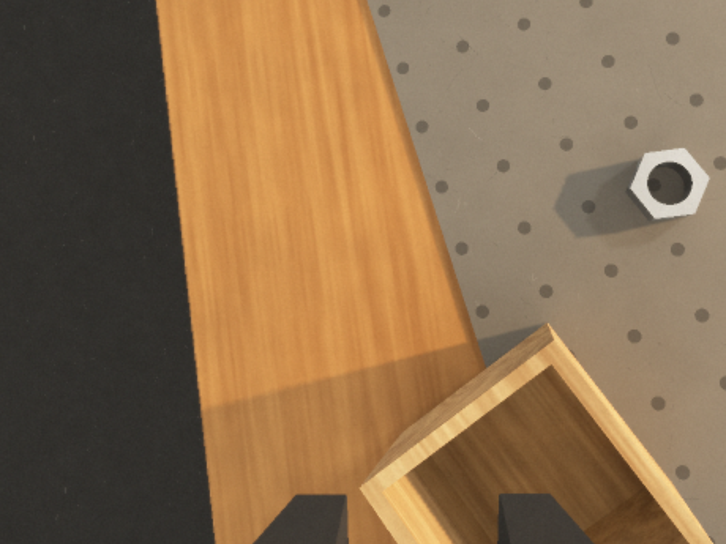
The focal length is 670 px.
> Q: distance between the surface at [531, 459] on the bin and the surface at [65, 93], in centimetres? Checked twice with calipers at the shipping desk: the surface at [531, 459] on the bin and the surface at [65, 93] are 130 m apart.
130 m can't be right. It looks like about 133.5 cm.
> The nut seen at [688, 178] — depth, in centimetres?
30.9 cm
